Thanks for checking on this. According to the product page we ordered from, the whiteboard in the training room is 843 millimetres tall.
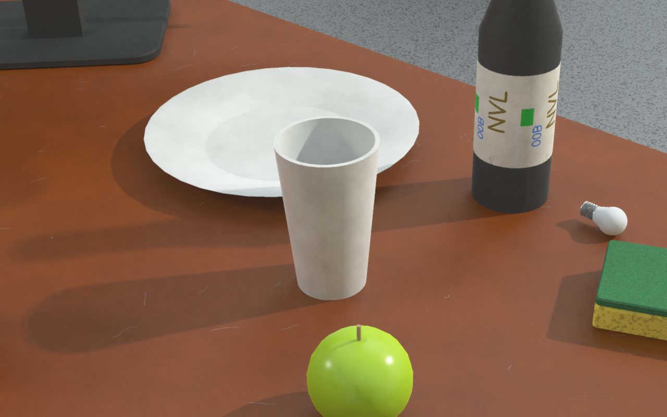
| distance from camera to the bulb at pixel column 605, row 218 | 776 millimetres |
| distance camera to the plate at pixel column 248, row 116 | 957 millimetres |
